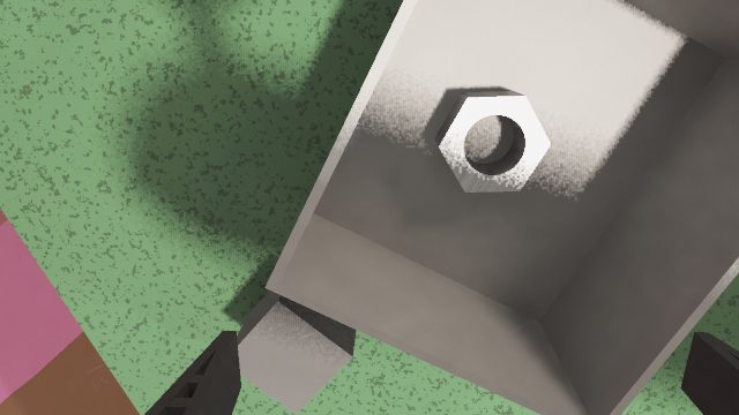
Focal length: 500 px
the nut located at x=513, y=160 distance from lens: 21 cm
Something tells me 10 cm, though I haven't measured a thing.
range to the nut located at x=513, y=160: 21 cm
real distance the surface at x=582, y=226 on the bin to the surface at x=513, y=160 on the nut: 5 cm
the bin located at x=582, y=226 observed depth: 23 cm
